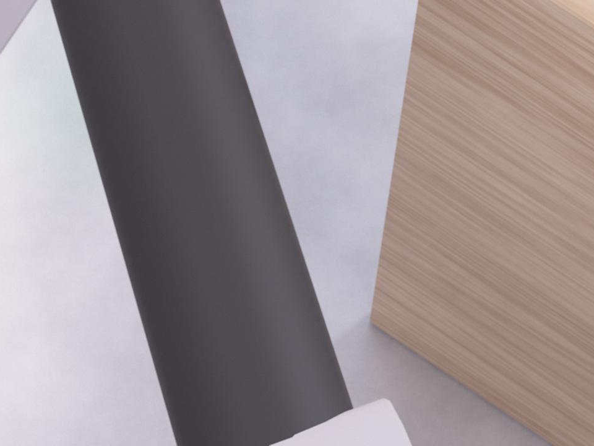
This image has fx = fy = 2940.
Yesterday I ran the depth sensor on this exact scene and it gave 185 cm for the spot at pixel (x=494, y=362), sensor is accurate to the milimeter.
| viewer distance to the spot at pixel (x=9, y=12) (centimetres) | 293 |
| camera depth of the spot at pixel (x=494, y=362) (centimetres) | 185 |
